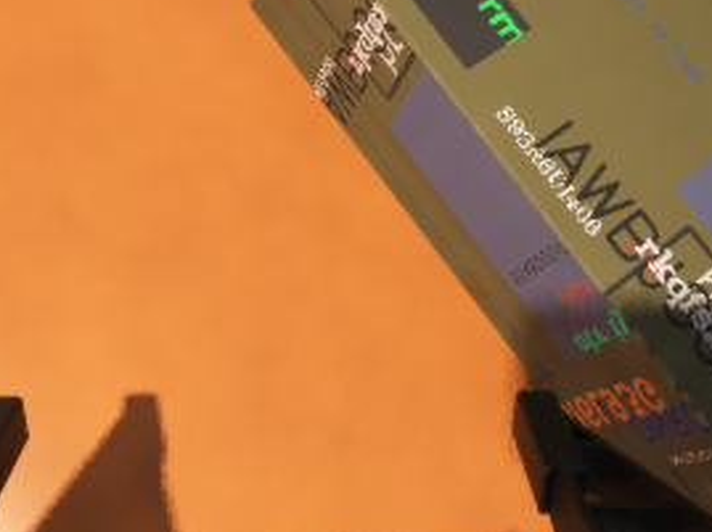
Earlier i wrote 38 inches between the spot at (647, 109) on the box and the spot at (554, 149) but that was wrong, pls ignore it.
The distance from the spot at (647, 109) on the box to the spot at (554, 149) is 1 inch.
